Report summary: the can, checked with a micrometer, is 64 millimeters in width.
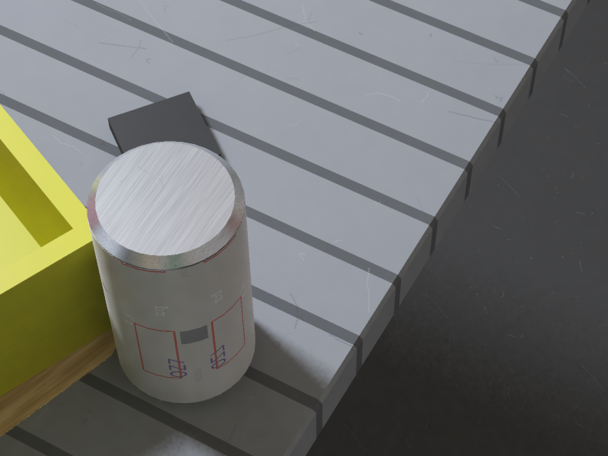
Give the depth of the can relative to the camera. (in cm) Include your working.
Physical size ≈ 6.4 cm (given)
Edges: (101, 279), (249, 265)
Size in pixels = √((249 - 101)² + (279 - 265)²) = 149 px
Focal length ≈ 1540 px
Depth = focal length × physical size / size in pixels = 1540 × 6.4 / 149 = 66.1 cm
